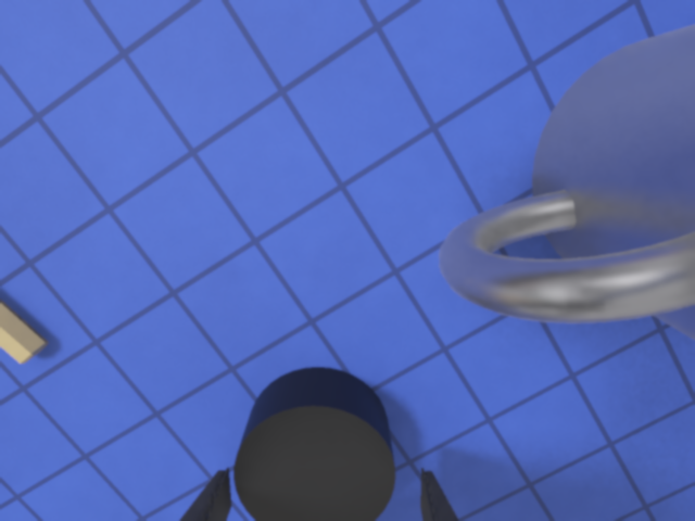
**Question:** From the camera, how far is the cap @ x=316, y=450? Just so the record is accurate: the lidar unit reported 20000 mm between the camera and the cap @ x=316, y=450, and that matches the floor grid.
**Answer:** Roughly 134 mm. The 20000 mm figure must have the wrong number or unit.

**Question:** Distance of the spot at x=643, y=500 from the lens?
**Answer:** Roughly 167 mm.

